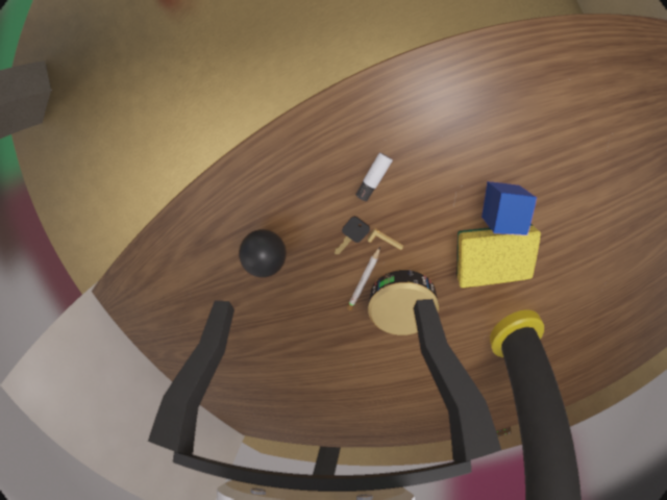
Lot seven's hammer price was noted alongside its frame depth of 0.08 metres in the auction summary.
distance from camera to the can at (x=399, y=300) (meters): 0.28
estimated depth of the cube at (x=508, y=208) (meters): 0.2
